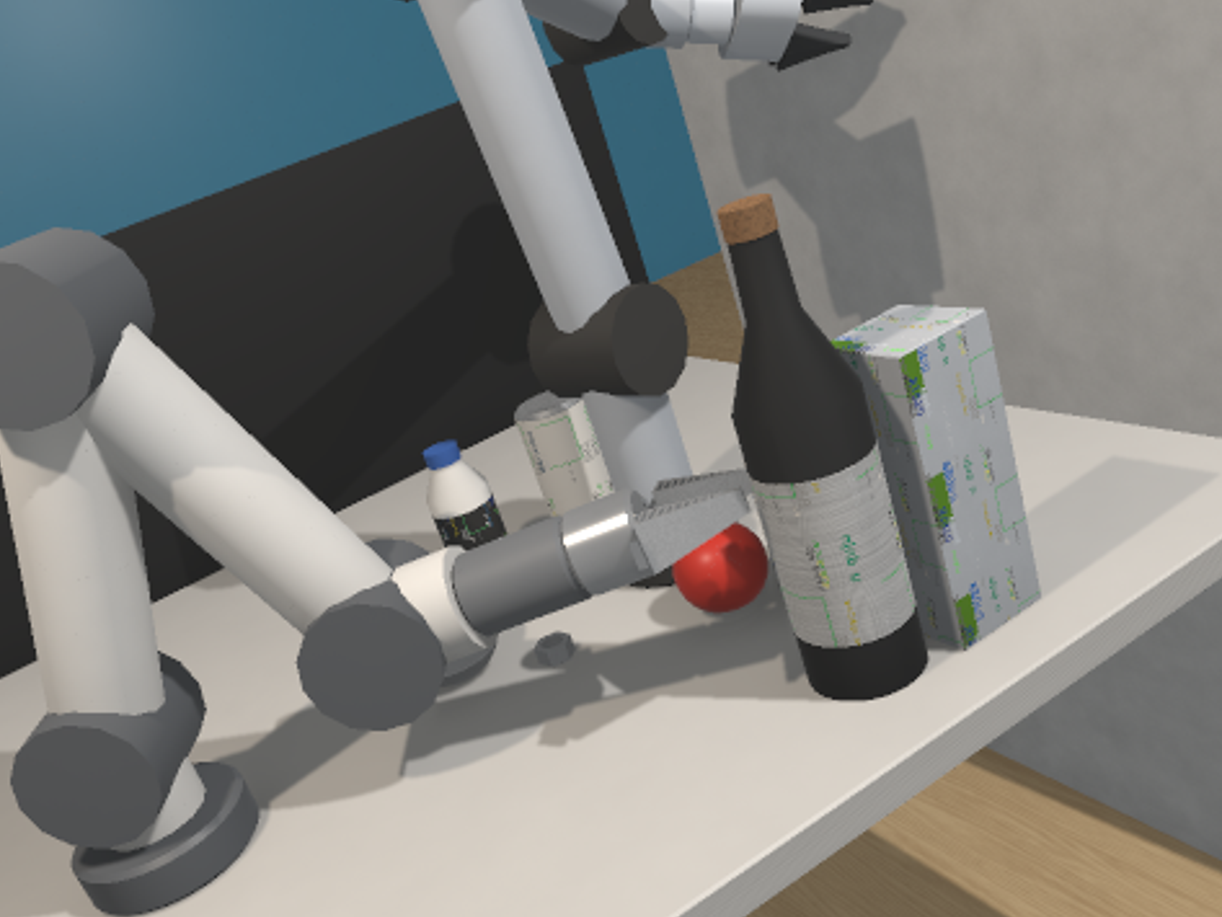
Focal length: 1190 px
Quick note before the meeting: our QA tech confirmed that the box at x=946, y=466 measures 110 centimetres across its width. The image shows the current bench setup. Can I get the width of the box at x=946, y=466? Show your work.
110 centimetres can't be right, so I'll go by the picture.
Depth ≈ 71.0 cm
Opposite edges: (889, 490), (1010, 453)
Span in the image = √((1010 − 889)² + (490 − 453)²) = 127 px
Actual span = depth × span in the image / focal length = 71.0 × 127 / 1190 = 7.6 cm
